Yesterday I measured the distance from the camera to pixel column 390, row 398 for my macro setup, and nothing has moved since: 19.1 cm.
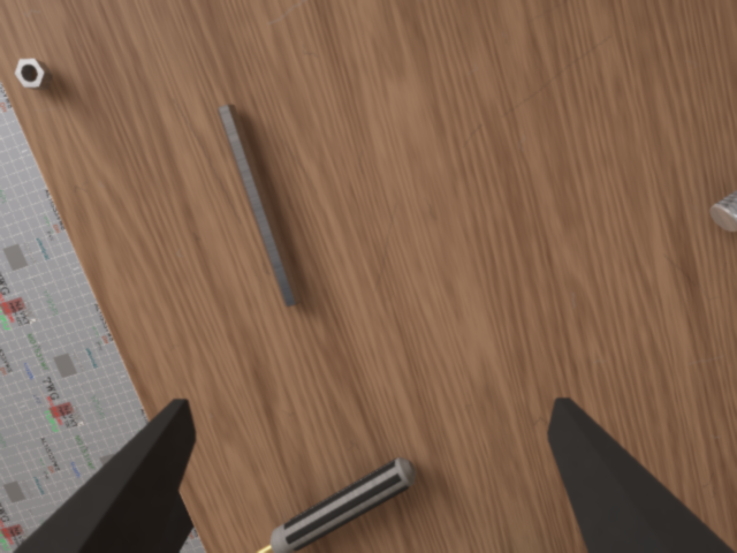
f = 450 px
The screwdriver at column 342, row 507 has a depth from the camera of 18.8 cm.
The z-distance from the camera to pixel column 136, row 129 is 17.4 cm.
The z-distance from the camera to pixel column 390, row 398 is 19.1 cm.
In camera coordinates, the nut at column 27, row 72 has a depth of 17 cm.
